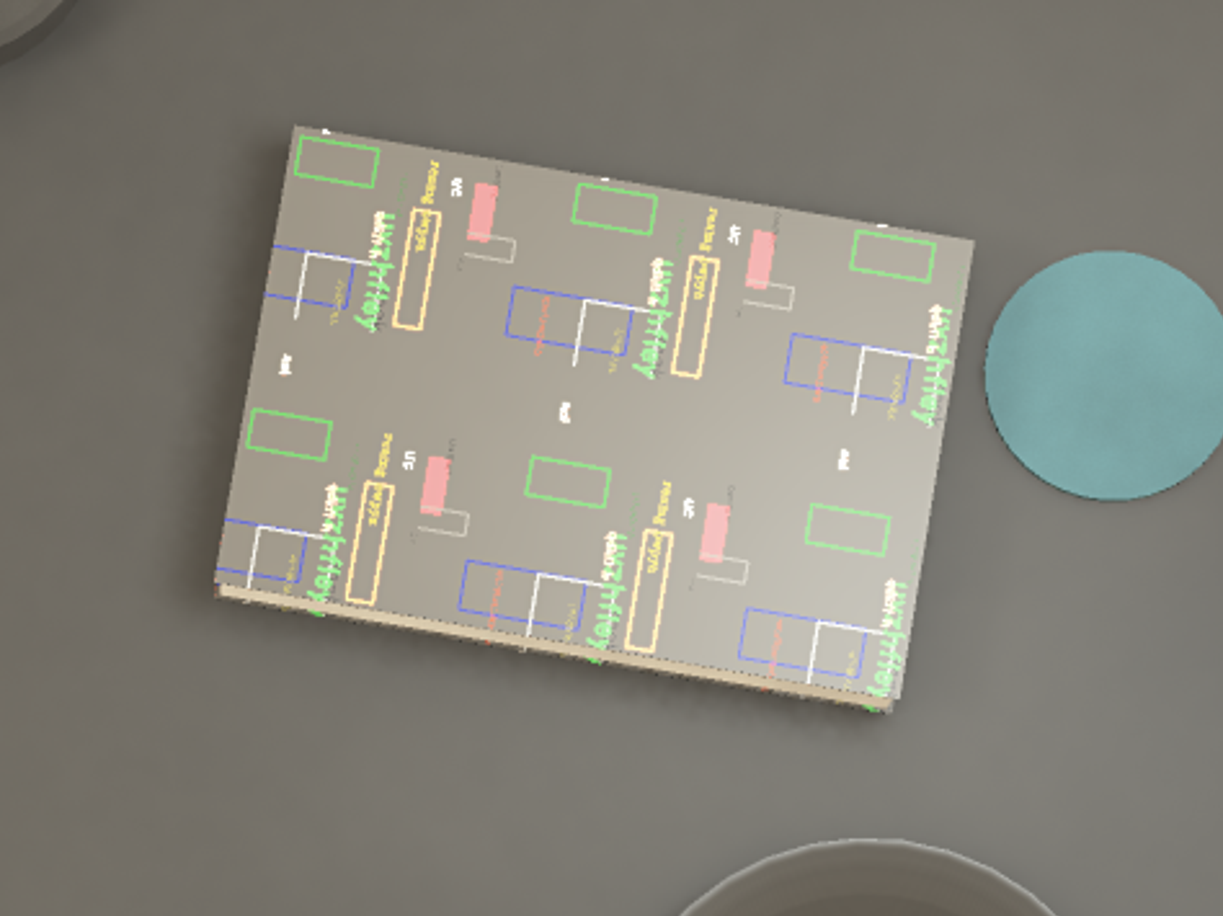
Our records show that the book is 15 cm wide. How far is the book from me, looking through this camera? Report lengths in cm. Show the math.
Physical size = 15.0 cm (your figure)
Opposite edges: (554, 654), (634, 183)
Size in the image = √((634 − 554)² + (654 − 183)²) = 478 px
Focal length ≈ 8050 px
Depth = focal length × physical size ÷ size in the image = 8050 × 15.0 ÷ 478 = 252.6 cm
